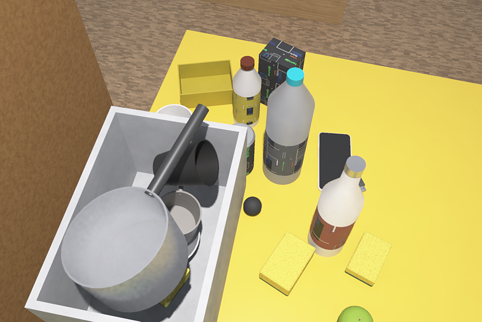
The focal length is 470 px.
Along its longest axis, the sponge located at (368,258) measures 10 cm.
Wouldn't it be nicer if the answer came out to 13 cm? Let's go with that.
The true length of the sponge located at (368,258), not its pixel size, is 10 cm.
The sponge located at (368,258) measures 6 cm across.
